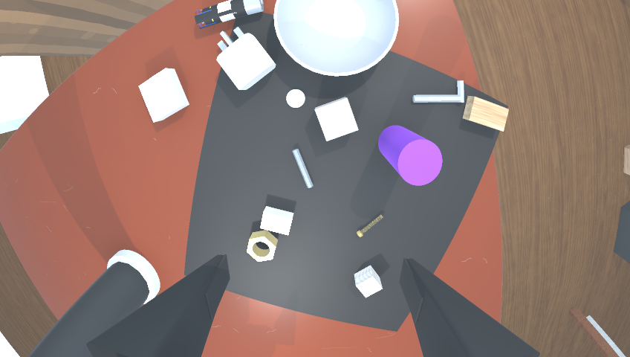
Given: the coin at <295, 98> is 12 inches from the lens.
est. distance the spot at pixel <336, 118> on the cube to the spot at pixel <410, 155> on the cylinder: 3.4 inches.
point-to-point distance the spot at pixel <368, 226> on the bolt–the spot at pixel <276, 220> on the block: 4.3 inches.
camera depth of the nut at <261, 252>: 14 inches.
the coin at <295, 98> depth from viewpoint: 12 inches.
